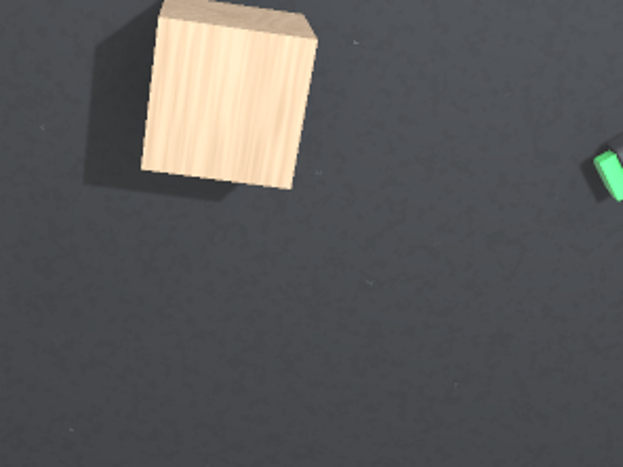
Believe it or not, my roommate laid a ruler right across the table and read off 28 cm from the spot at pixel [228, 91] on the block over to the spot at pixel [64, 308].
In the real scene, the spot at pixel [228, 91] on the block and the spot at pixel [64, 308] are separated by 28 cm, point to point.
